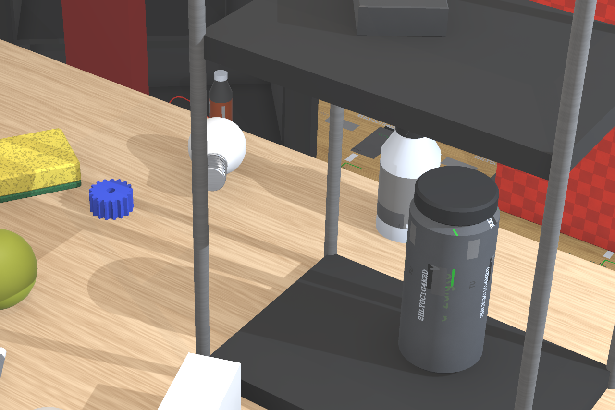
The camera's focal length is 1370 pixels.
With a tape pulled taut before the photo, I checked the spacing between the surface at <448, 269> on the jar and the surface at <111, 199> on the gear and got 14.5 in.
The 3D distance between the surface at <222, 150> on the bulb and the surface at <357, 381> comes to 12.2 in.
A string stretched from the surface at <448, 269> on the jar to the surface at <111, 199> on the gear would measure 14.5 in.
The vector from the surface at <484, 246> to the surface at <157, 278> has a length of 12.3 in.
